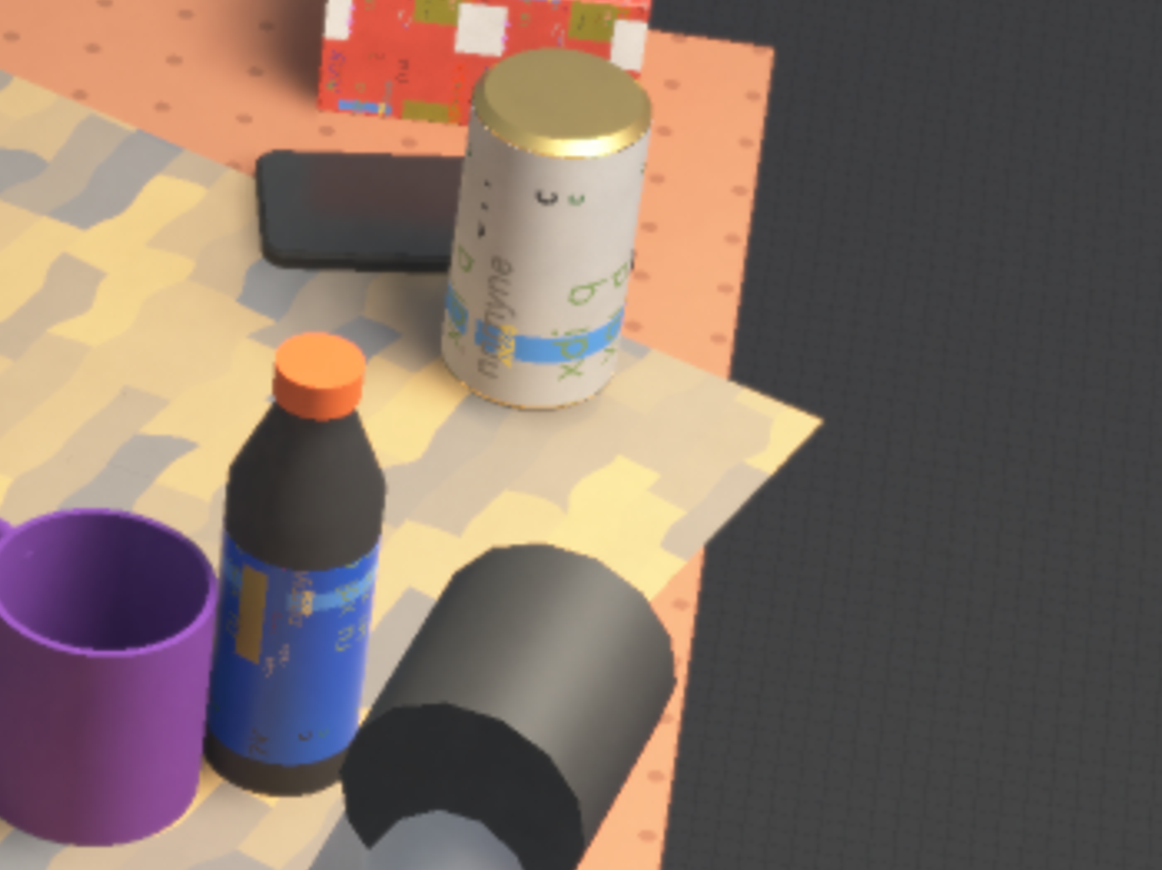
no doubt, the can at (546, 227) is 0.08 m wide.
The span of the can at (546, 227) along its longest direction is 0.16 m.
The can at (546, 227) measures 0.08 m across.
